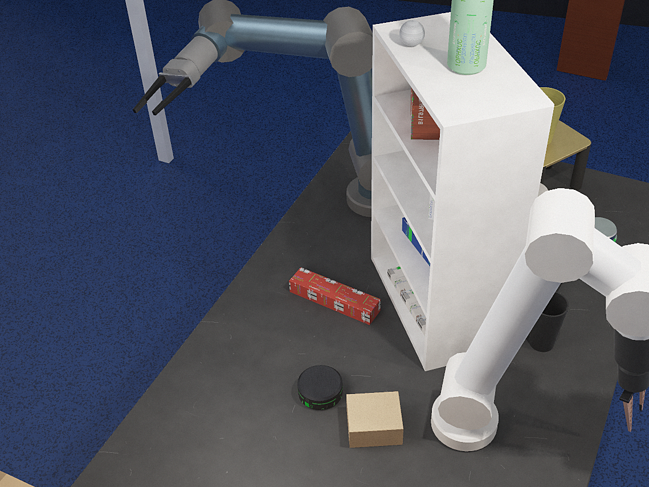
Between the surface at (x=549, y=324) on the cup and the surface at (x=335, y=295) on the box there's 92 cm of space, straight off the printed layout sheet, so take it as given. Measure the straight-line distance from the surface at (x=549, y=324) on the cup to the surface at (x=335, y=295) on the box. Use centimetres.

92 cm.

